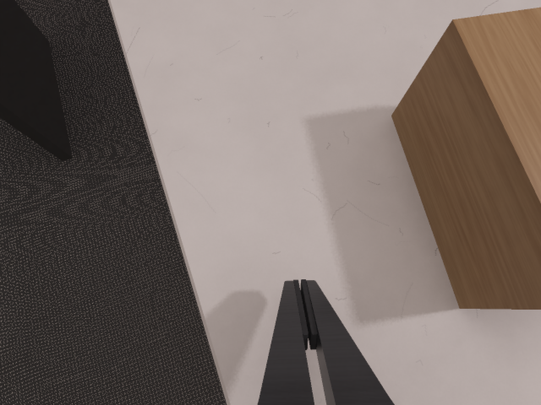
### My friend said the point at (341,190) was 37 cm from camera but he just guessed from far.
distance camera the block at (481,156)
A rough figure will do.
13 cm

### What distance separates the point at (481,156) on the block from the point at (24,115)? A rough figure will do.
119 cm

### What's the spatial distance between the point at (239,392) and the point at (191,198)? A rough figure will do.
10 cm

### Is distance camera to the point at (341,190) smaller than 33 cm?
Yes

